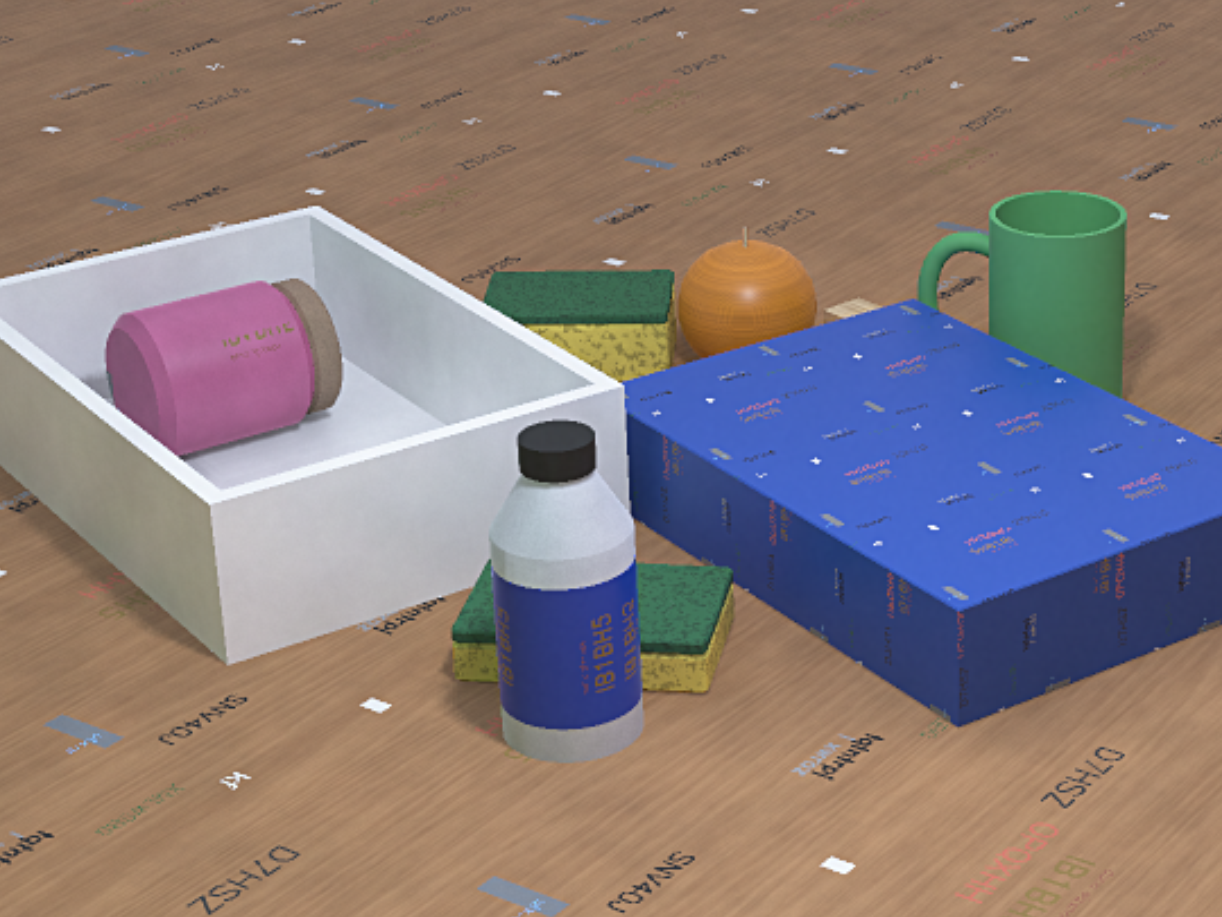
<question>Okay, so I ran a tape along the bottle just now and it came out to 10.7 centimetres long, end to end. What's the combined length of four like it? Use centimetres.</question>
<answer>42.8 centimetres</answer>
